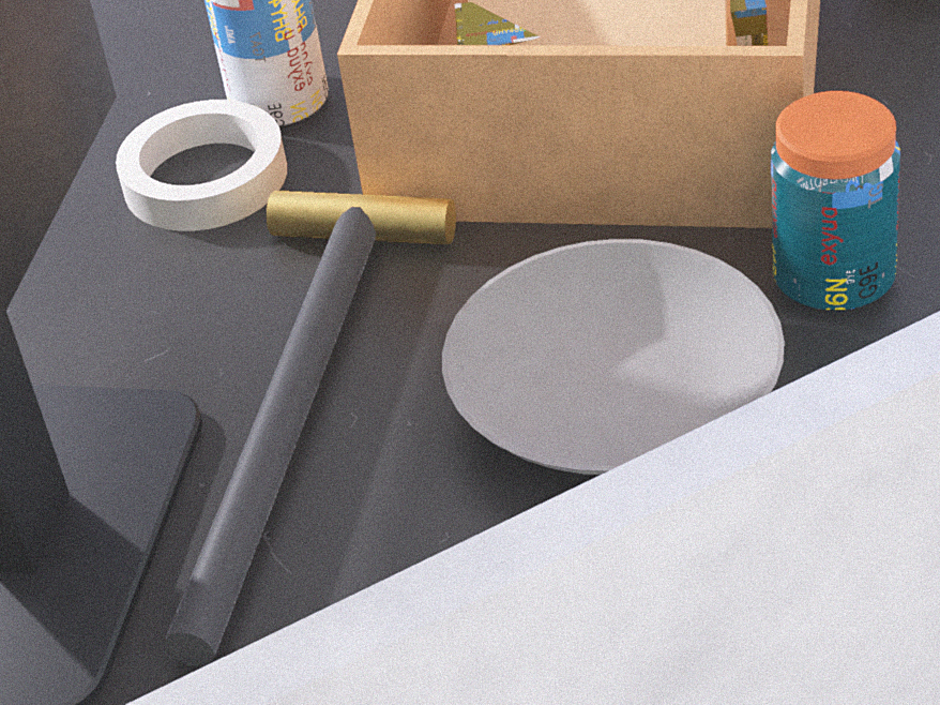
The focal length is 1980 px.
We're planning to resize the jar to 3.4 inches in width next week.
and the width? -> That'd be about 2.6 inches.
